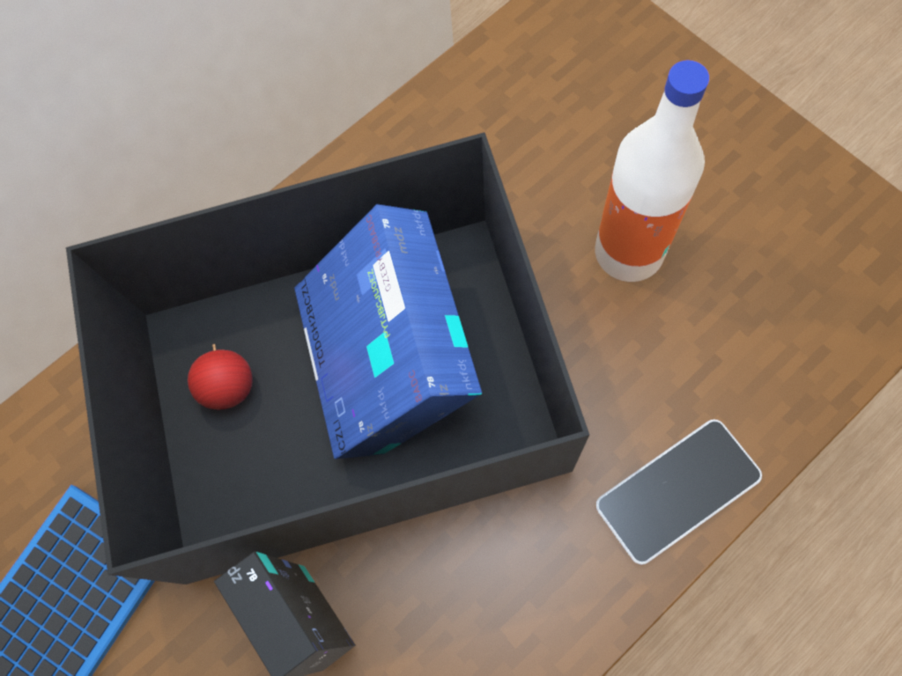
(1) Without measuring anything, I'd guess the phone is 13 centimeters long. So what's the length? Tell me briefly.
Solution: 15.6 centimeters end to end.
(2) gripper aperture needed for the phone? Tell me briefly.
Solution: I'd put it at 7.3 centimeters.
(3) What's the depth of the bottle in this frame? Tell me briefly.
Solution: The depth is 69.9 centimeters.
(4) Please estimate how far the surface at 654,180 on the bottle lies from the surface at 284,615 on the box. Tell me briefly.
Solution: ~46.6 centimeters
